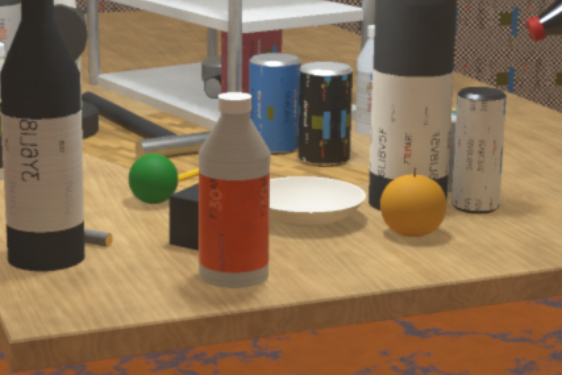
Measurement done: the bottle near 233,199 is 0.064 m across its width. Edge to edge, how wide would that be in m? 0.064 m
